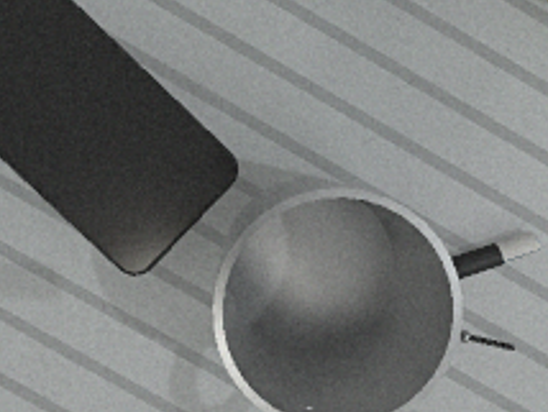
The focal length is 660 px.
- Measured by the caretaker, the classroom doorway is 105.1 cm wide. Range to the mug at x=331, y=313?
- 30.4 cm
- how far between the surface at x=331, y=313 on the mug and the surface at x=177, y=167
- 9.6 cm
